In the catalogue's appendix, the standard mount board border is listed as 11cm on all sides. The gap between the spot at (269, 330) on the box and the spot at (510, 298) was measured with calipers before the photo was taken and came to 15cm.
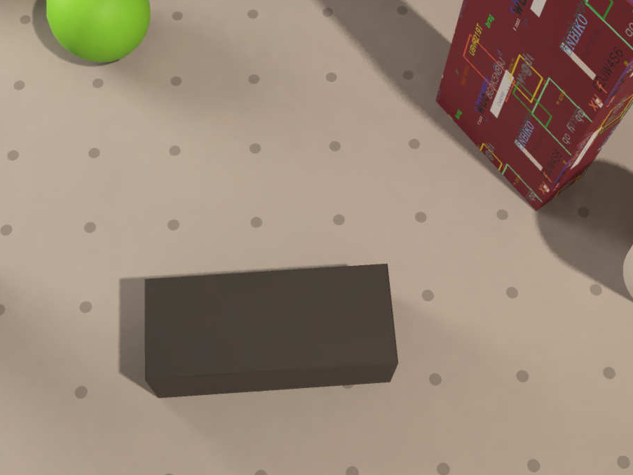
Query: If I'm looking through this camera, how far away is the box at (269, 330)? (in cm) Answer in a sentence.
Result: In camera coordinates, the box at (269, 330) has a depth of 45.7 cm.
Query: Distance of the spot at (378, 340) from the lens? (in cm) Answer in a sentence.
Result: In camera coordinates, the spot at (378, 340) has a depth of 45.6 cm.
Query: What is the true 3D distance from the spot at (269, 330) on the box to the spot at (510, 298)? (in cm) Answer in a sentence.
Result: Measured point to point, the spot at (269, 330) on the box and the spot at (510, 298) are 15 cm apart.
